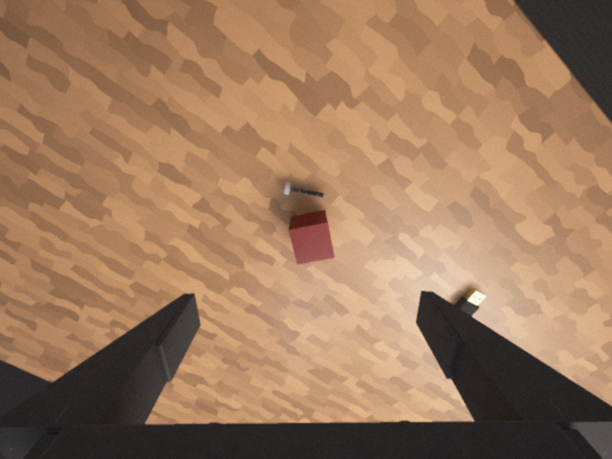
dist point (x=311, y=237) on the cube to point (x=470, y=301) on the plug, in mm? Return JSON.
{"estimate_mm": 163}
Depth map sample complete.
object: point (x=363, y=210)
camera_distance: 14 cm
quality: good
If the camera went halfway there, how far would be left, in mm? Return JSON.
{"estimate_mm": 70}
